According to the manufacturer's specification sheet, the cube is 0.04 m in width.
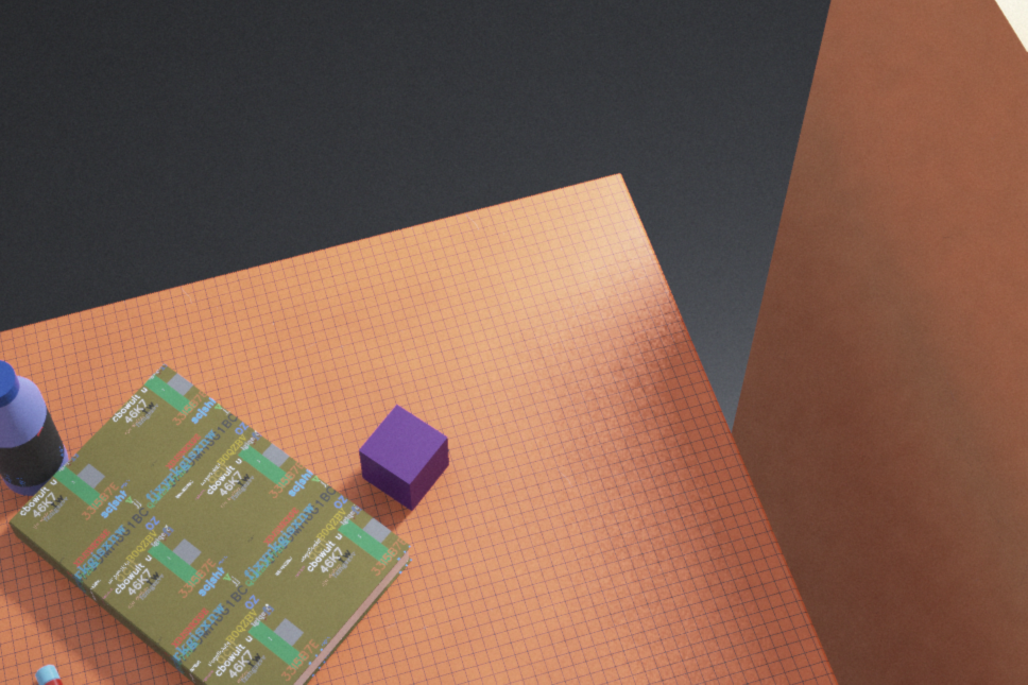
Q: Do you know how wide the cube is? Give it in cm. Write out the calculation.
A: Physical span ~ 4.0 cm, as given
So the width is 4.0 cm.
